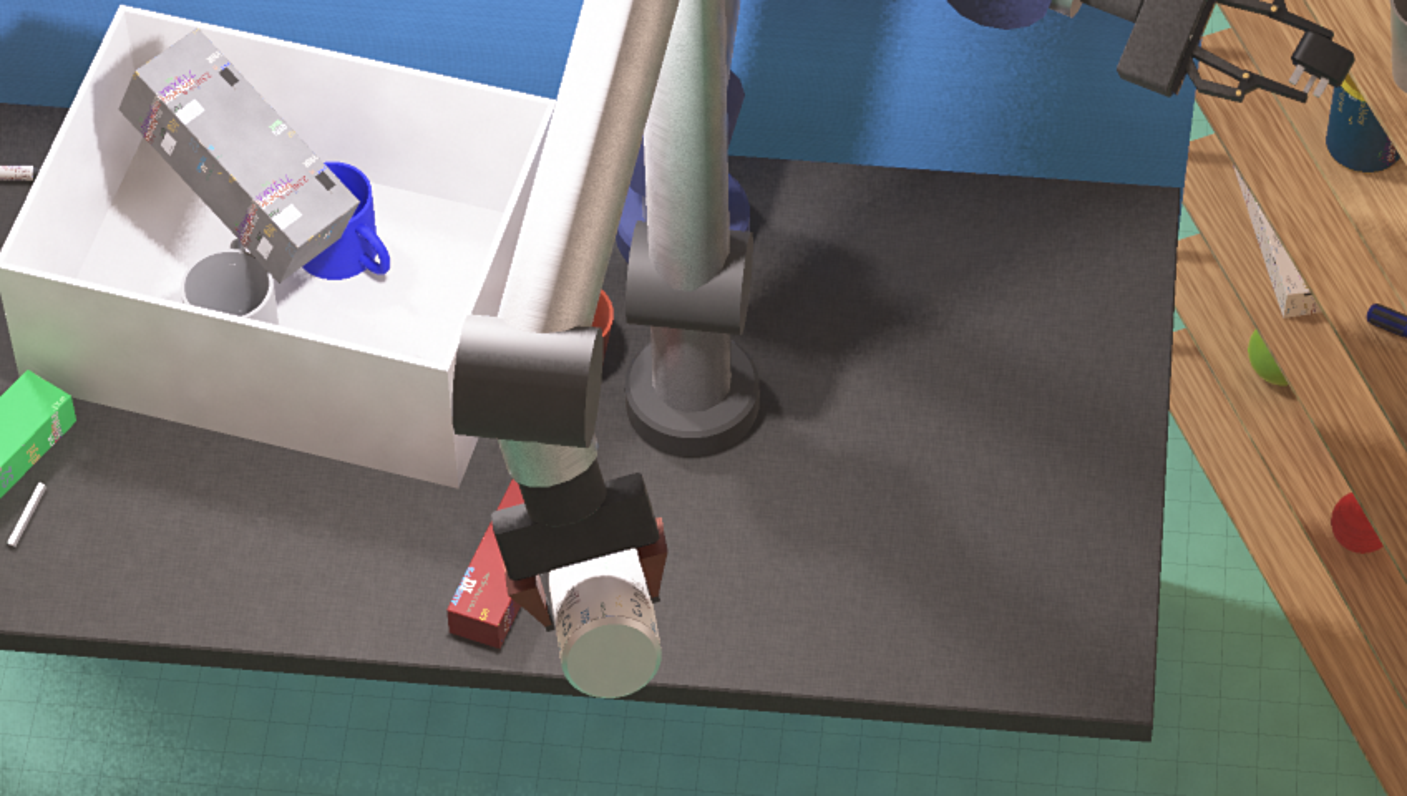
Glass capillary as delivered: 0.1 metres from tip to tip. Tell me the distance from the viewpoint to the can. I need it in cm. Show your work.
True size ≈ 7.2 cm
Endpoints: (558, 635), (654, 618)
Apparent size = √((654 - 558)² + (635 - 618)²) = 97 px
Focal length ≈ 4550 px
Depth = focal length × true size / apparent size = 4550 × 7.2 / 97 = 337.7 cm
